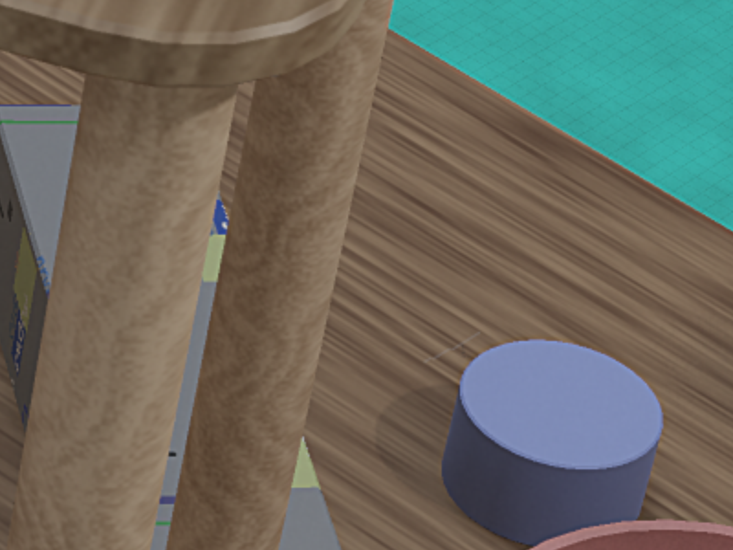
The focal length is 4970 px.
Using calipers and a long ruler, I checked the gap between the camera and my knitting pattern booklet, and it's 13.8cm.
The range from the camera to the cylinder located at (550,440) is 102.9cm.
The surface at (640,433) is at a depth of 103.7cm.
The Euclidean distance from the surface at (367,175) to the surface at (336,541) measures 18.5cm.
